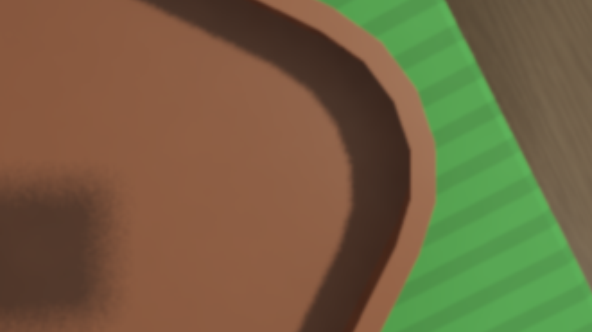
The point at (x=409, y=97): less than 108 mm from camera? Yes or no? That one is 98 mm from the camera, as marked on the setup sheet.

Yes.

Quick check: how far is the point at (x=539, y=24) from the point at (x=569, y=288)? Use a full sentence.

The straight-line distance between the point at (x=539, y=24) and the point at (x=569, y=288) is 776 mm.

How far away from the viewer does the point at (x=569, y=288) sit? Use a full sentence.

Measured from the camera, the point at (x=569, y=288) is 119 mm away.

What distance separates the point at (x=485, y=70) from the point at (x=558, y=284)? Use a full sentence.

The vector from the point at (x=485, y=70) to the point at (x=558, y=284) has a length of 757 mm.

